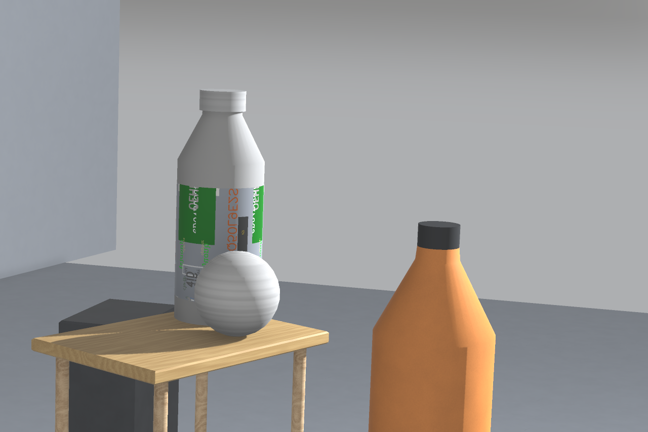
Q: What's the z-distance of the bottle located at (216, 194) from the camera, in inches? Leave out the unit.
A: 34.8
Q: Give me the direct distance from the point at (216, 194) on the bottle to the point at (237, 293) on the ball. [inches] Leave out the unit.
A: 3
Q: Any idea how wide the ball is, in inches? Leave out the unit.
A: 2
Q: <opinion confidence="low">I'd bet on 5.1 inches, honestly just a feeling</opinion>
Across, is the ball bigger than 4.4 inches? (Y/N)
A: N
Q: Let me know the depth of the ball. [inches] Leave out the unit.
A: 33.2
